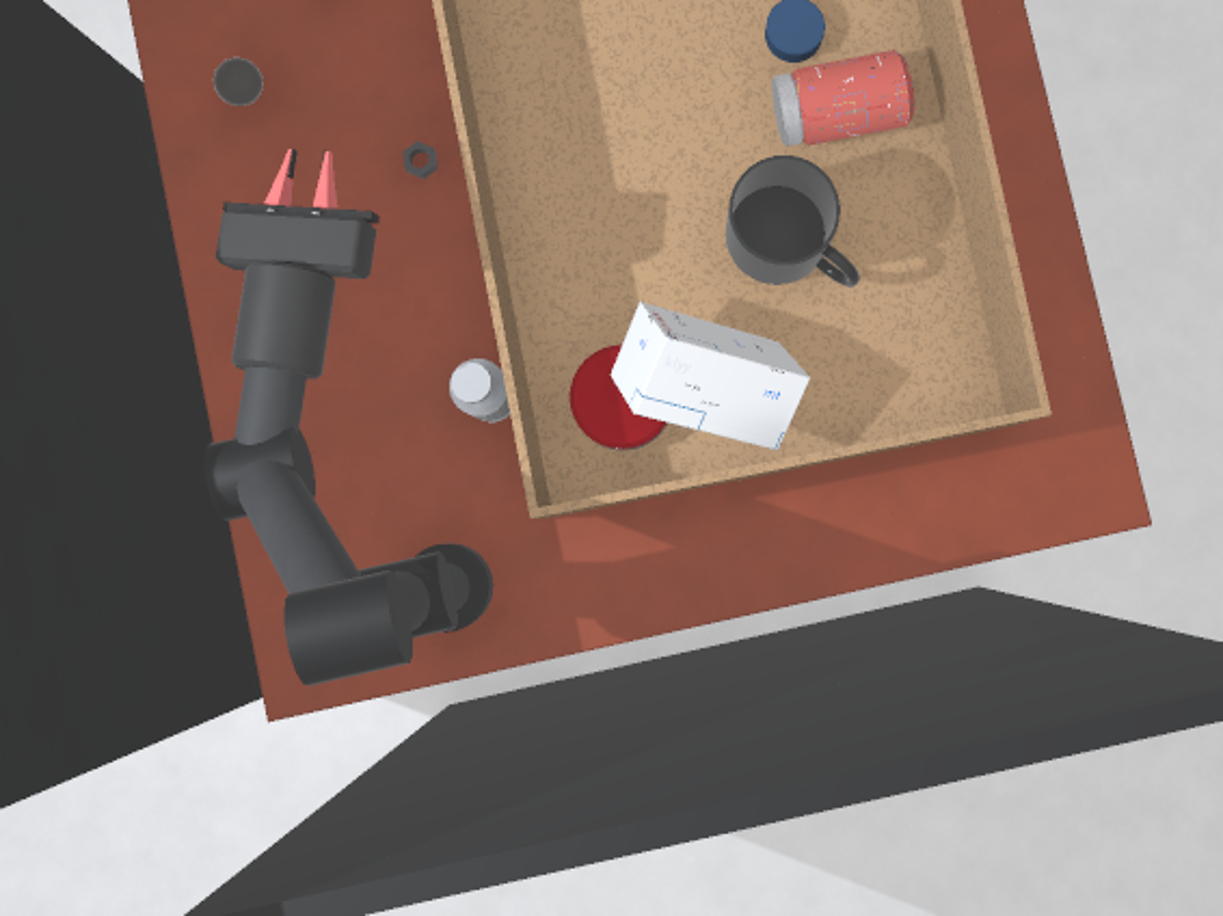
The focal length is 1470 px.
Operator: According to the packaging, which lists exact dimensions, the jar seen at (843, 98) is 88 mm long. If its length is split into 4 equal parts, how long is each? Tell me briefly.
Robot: That would be 22 mm.
